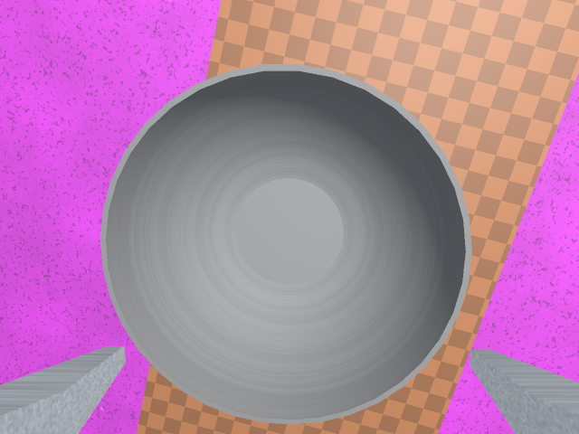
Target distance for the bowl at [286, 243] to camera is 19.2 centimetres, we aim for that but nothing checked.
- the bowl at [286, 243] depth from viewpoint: 23.8 centimetres
